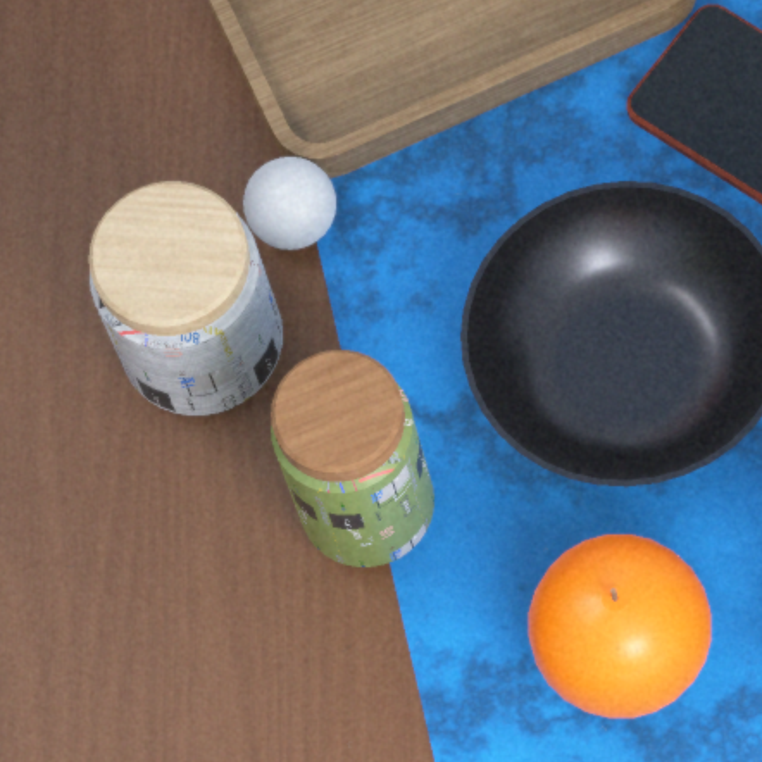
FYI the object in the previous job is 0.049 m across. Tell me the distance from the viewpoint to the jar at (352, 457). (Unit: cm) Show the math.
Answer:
Real size ≈ 5.8 cm
Edges: (286, 480), (417, 436)
Apparent size = √((417 - 286)² + (480 - 436)²) = 138 px
Focal length ≈ 4120 px
Distance = focal length · real size / apparent size = 4120 · 5.8 / 138 = 173.2 cm
